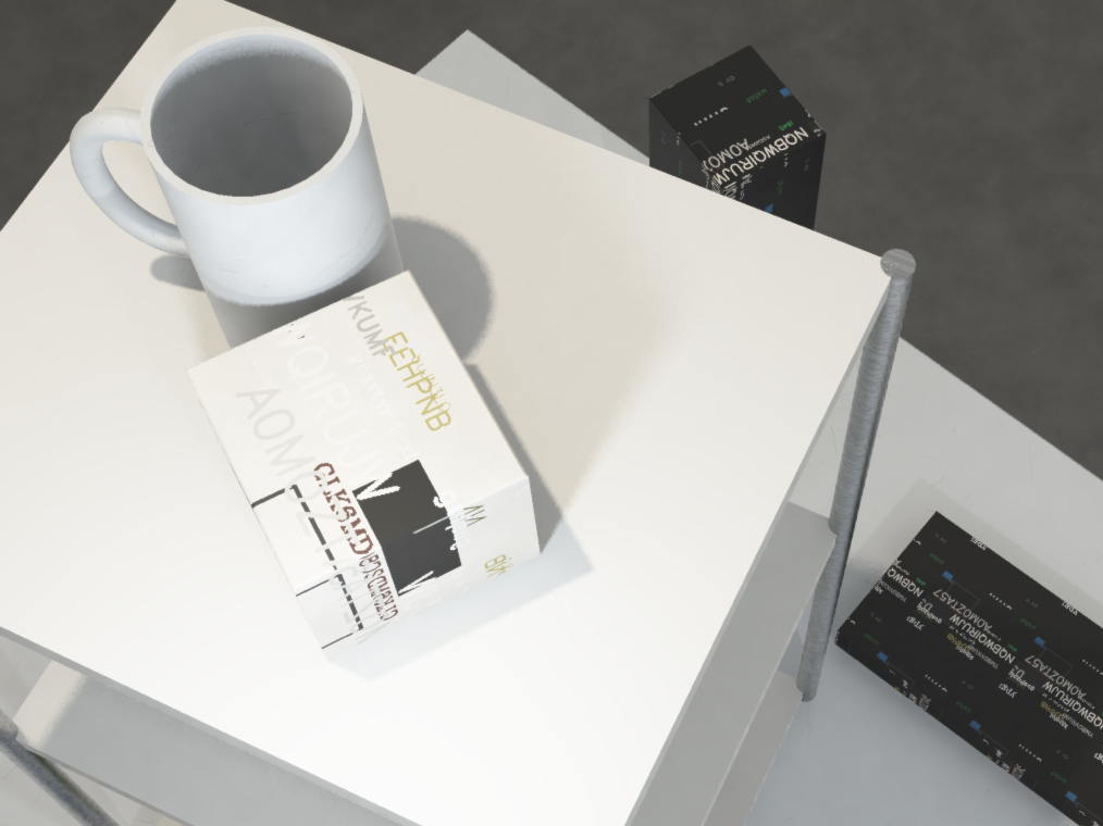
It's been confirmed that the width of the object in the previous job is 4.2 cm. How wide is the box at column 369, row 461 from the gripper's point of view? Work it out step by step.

Depth ≈ 53.7 cm
Opposite edges: (256, 514), (485, 401)
Size in pixels = √((485 - 256)² + (514 - 401)²) = 255 px
Focal length ≈ 1800 px
Physical size = depth · size in pixels / focal length = 53.7 · 255 / 1800 = 7.6 cm
